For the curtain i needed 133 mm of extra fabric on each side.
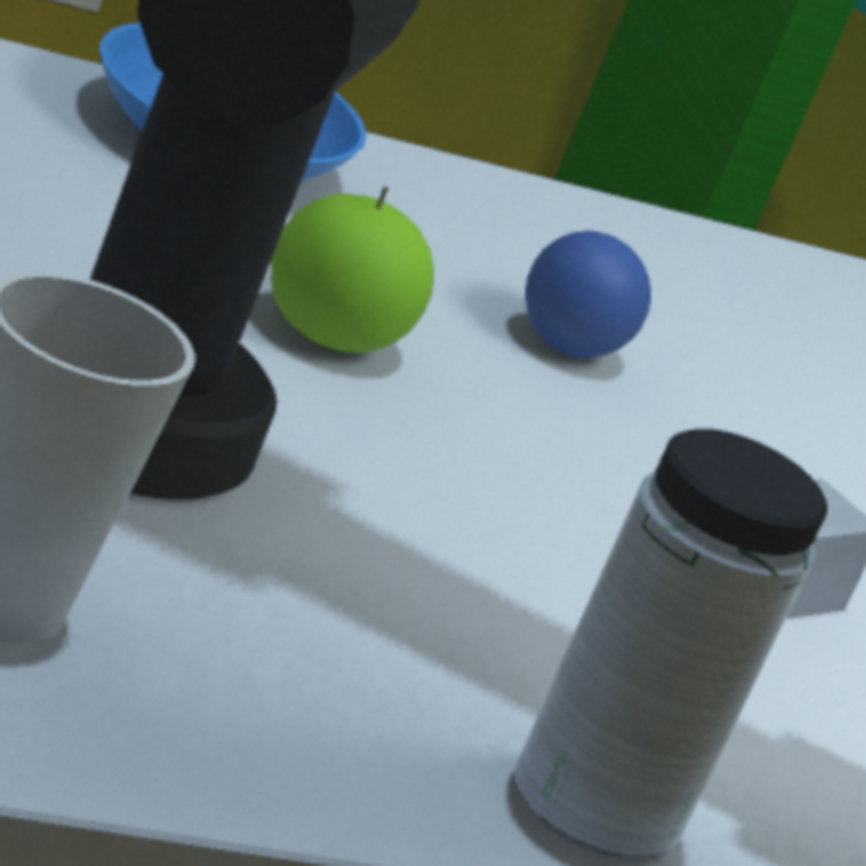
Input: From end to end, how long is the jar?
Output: 155 mm.
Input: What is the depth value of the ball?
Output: 1592 mm.
